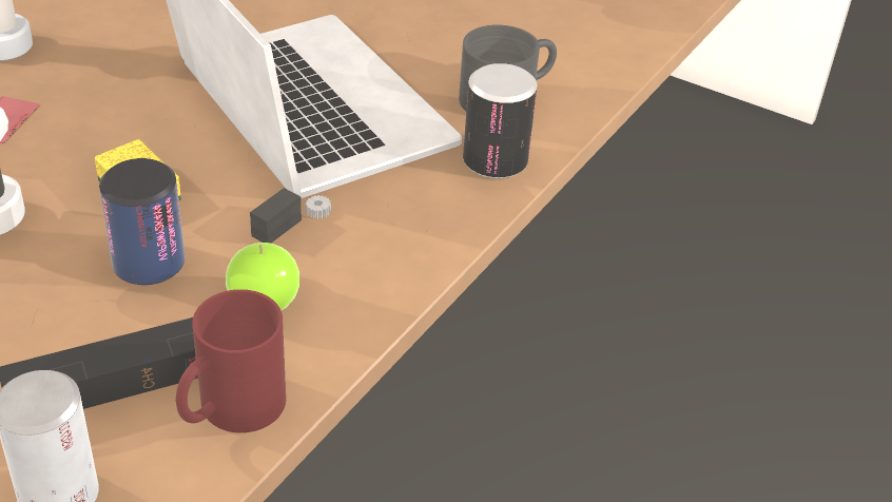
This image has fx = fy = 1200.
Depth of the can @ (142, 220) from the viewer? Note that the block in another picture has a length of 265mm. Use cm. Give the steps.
Actual size: about 12.4 cm
Edge pixels: (133, 159), (153, 282)
Size in the image = sqrt((153 - 133)^2 + (282 - 159)^2) = 125 px
Distance from the camera = focal length * actual size / size in the image = 1200 * 12.4 / 125 = 119.0 cm
